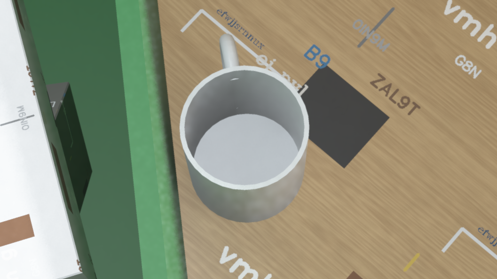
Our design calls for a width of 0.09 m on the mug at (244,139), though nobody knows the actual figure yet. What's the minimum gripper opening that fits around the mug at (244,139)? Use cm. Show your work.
Depth ≈ 76.9 cm
Endpoints: (185, 103), (304, 168)
Apparent size = √((304 − 185)² + (168 − 103)²) = 136 px
Focal length ≈ 1210 px
Actual size = depth × apparent size ÷ focal length = 76.9 × 136 ÷ 1210 = 8.6 cm
